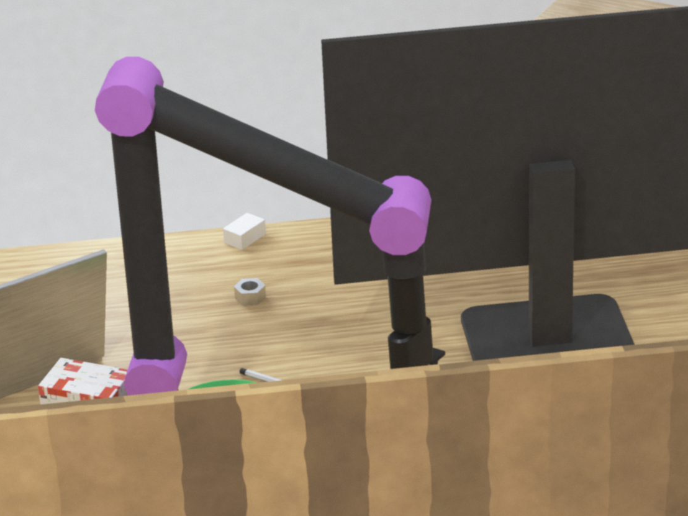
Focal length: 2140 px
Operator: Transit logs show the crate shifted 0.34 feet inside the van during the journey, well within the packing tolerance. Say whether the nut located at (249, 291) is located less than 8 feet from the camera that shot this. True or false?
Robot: false
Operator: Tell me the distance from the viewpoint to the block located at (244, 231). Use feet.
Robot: 10.3 feet
